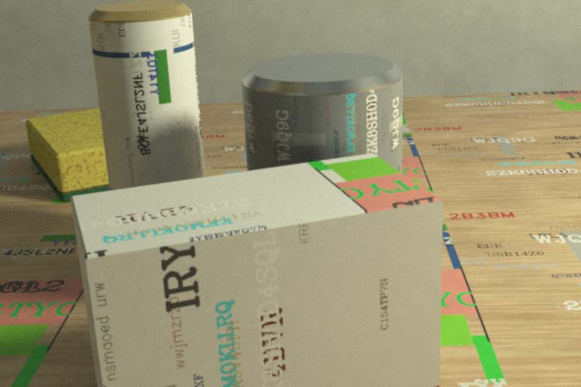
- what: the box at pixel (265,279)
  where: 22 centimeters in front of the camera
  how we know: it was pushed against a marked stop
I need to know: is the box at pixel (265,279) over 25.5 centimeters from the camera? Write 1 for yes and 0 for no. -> 0
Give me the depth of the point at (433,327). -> That's 24.2 centimeters.
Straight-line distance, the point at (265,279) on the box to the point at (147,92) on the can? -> It comes to 13.2 centimeters.
